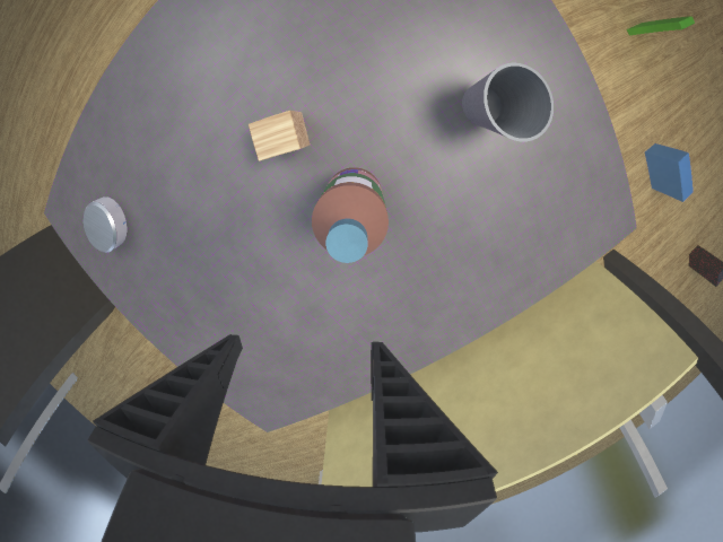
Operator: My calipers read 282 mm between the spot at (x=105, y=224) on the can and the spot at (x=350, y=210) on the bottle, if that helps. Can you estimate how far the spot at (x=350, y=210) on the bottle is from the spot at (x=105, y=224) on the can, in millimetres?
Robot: 282 mm.
